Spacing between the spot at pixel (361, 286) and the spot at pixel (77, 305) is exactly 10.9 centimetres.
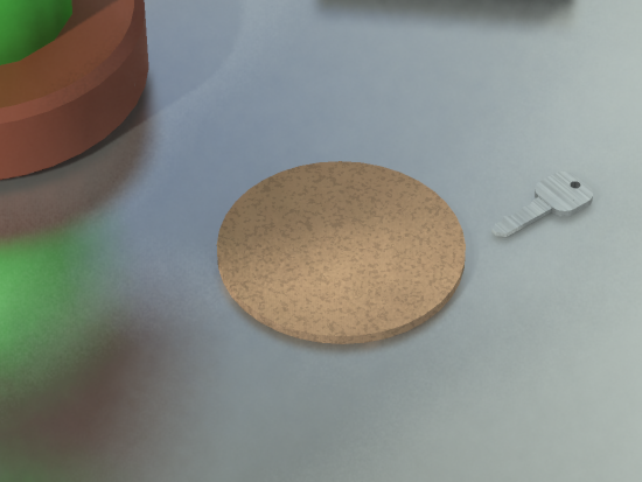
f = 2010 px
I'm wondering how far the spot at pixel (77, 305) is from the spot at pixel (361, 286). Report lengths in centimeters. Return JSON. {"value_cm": 10.9}
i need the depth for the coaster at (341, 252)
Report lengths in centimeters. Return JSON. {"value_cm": 78.9}
